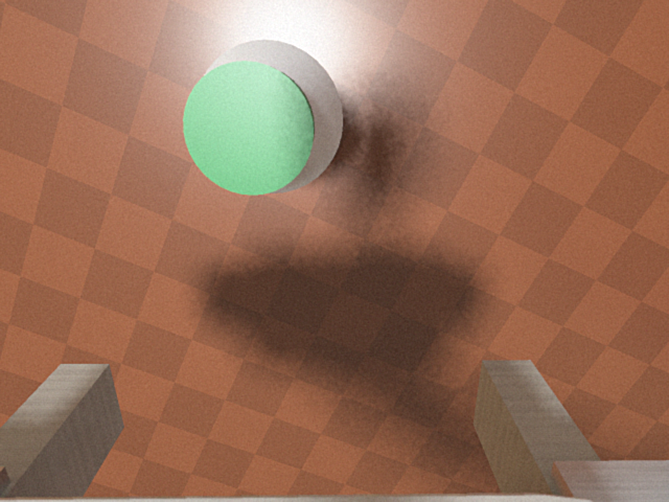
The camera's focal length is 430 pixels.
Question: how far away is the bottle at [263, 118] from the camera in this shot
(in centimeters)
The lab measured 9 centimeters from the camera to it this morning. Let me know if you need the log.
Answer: 9 centimetres

